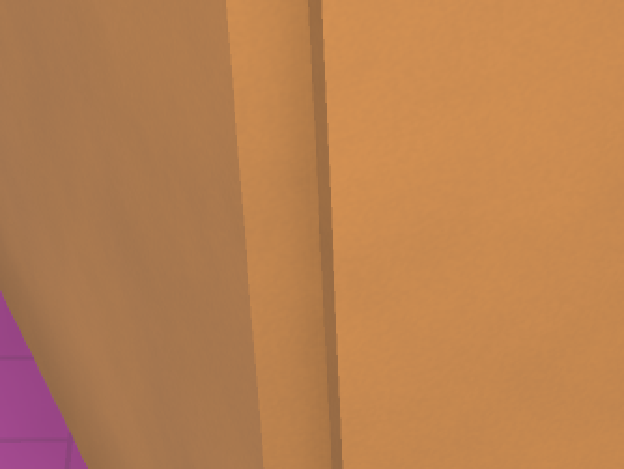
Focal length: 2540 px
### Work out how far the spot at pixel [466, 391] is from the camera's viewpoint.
11.9 in.

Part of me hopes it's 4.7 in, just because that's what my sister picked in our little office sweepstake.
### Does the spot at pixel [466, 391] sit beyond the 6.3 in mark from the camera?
Yes.

